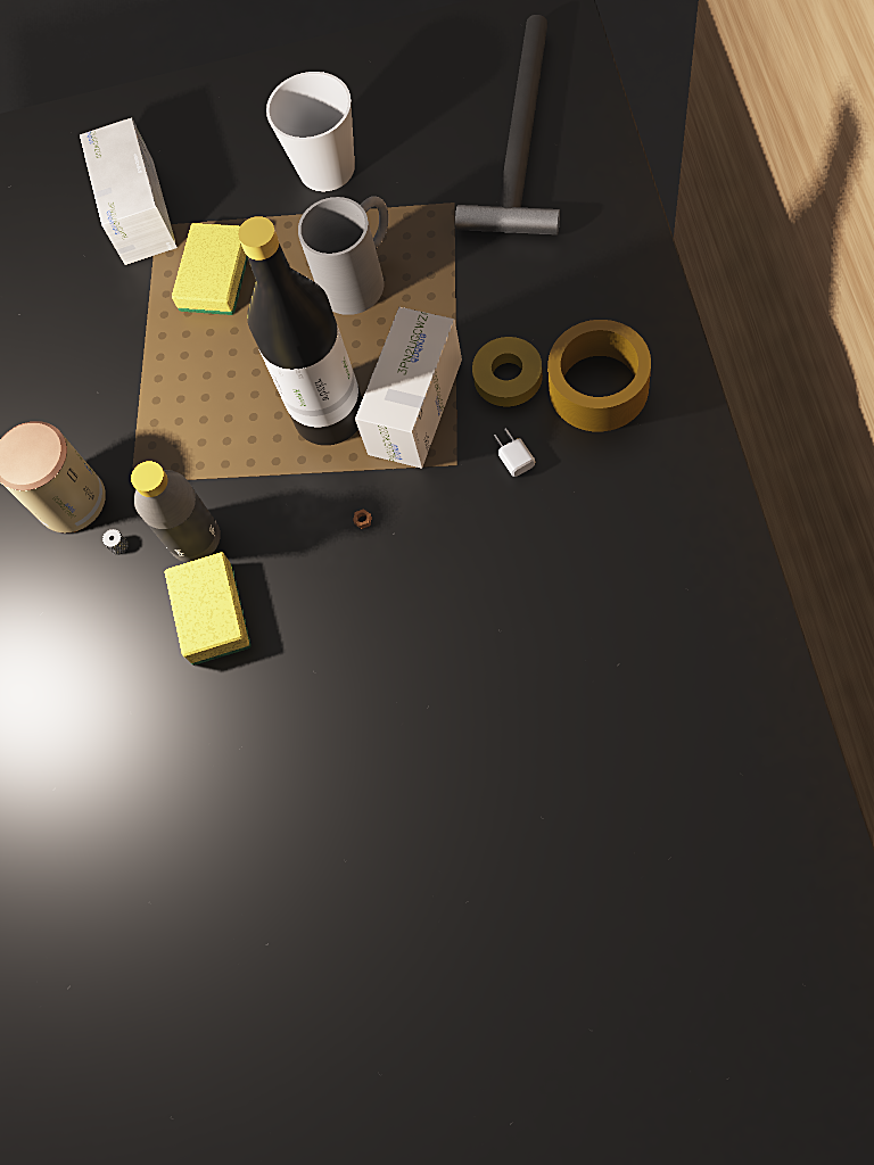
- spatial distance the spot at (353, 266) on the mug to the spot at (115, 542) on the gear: 0.37 m.
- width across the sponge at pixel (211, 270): 0.07 m.
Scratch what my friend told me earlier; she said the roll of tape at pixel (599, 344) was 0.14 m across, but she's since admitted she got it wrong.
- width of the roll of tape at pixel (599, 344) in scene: 0.1 m.
